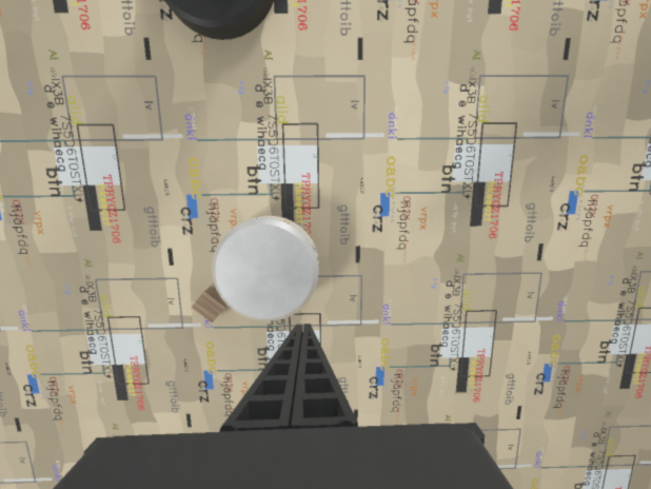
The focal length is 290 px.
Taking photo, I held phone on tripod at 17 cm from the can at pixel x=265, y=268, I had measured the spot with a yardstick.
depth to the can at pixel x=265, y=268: 17 cm.
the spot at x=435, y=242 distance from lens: 19.7 cm.
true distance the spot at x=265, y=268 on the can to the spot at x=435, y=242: 11.5 cm.
